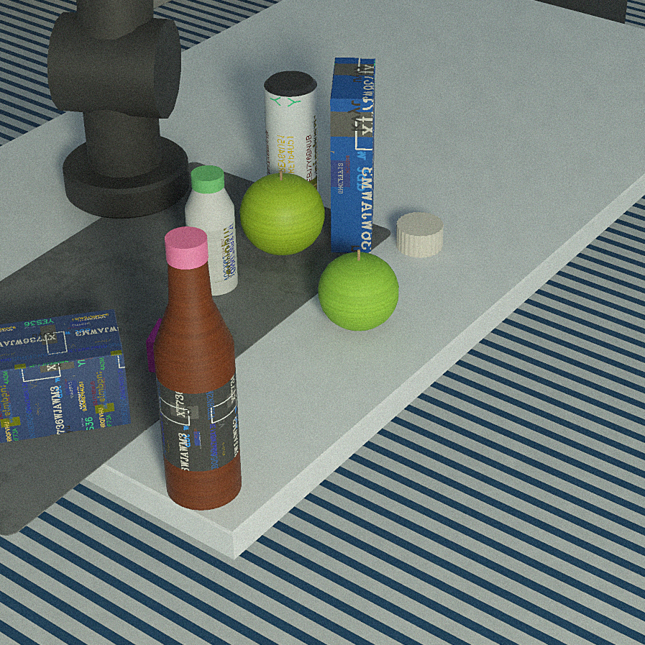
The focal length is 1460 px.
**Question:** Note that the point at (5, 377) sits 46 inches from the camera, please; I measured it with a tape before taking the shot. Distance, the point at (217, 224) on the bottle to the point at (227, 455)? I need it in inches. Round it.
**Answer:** 11 inches

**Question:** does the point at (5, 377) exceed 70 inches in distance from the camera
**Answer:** nope

